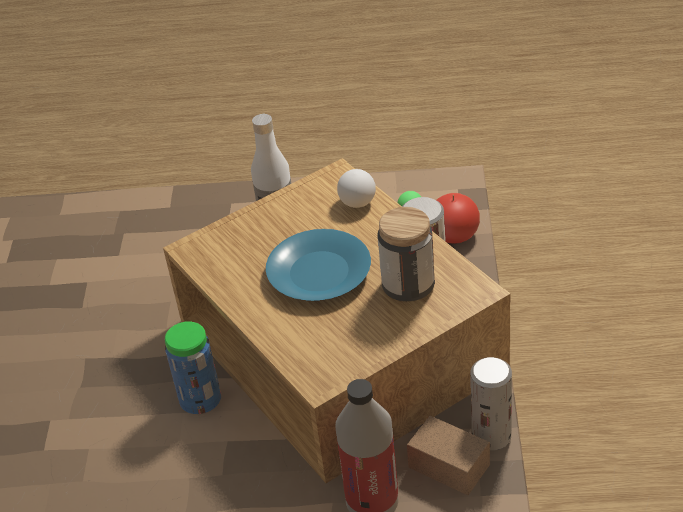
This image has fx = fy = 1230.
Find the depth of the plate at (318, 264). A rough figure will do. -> 1.7 m.
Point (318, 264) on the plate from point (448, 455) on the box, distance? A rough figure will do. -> 0.3 m.
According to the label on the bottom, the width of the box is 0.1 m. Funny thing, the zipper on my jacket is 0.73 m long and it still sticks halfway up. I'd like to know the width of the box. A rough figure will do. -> 0.1 m.
